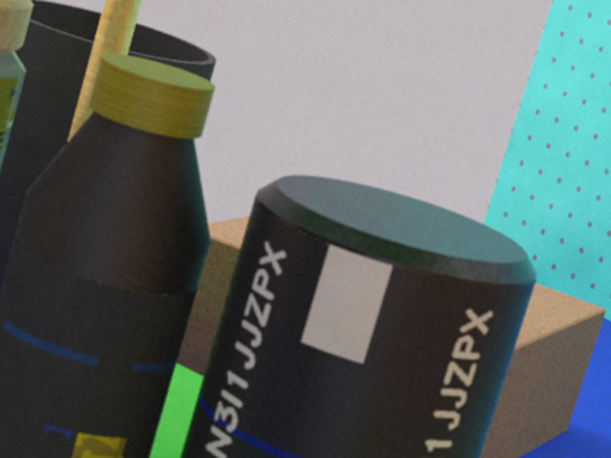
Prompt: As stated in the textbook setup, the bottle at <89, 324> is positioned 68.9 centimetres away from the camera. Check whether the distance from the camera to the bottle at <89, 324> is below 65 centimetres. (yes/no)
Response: No.

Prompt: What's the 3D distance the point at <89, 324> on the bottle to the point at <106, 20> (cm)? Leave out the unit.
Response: 30.6

